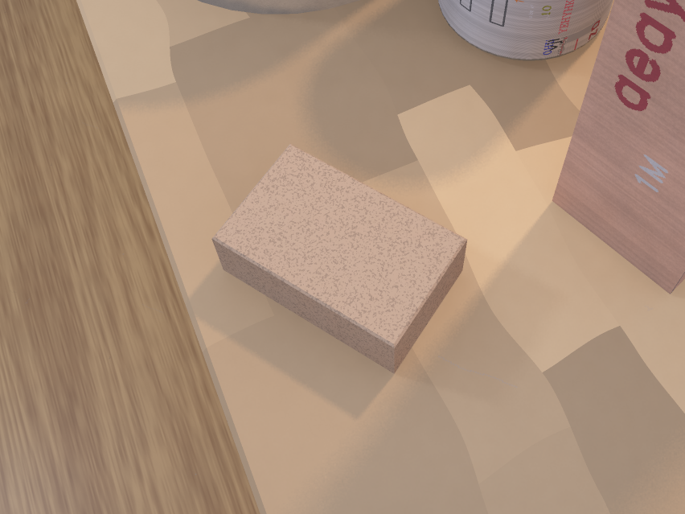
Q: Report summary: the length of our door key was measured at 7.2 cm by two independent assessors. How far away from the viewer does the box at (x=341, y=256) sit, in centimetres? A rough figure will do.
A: Approx. 29 cm.
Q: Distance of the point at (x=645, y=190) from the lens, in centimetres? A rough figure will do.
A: Approx. 28 cm.
